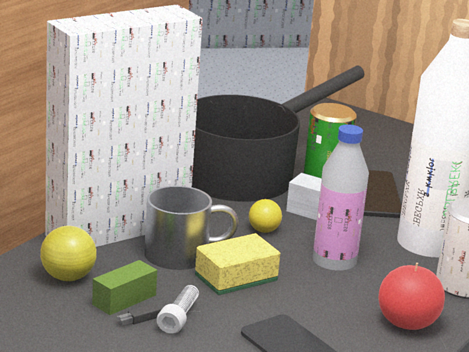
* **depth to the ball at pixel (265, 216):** 1.68 meters
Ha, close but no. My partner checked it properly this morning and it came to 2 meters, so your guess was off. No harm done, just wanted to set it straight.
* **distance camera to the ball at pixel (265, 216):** 2 meters
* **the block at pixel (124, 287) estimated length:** 0.1 meters
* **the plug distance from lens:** 1.75 meters
